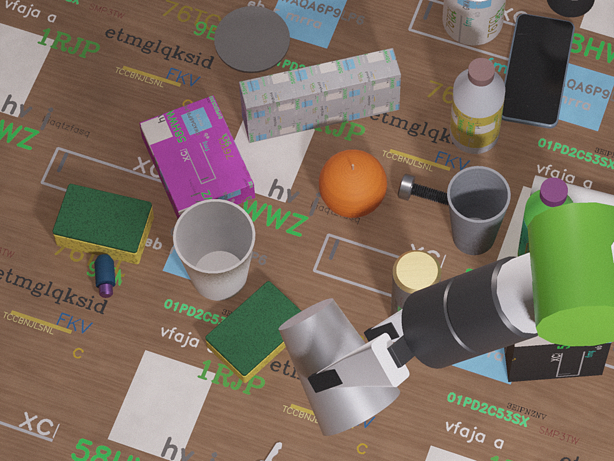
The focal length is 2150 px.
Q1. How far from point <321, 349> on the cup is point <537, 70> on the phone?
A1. Somewhere around 2.3 ft.

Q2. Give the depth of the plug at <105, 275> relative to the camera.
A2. About 8.1 ft from the camera.

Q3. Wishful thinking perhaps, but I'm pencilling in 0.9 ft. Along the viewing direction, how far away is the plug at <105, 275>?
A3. I'd say 8.1 ft.

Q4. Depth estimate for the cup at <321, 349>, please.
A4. Its depth is about 6.6 ft.

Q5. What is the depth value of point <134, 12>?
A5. Roughly 8.7 ft from the viewpoint.

